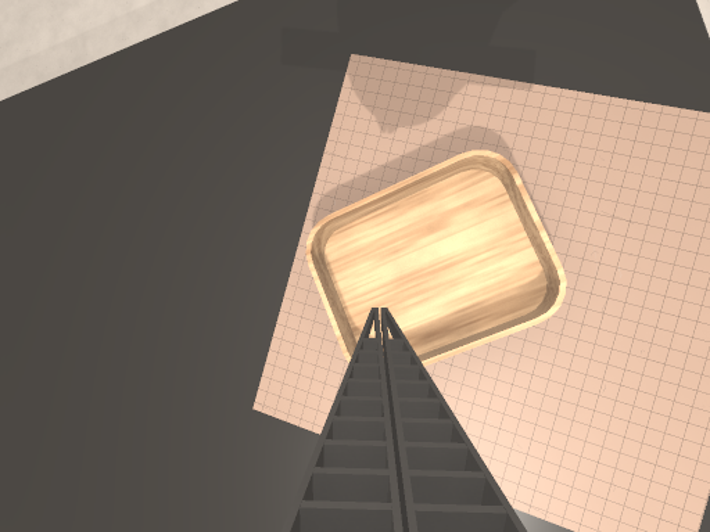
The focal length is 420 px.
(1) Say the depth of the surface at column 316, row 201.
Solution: 13.9 inches
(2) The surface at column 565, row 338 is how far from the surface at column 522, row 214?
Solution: 3.9 inches
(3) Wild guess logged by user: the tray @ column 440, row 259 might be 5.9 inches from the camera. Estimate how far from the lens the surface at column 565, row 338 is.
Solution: 12.1 inches
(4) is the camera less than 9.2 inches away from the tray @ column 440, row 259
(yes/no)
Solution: no
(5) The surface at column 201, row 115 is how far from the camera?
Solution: 15 inches
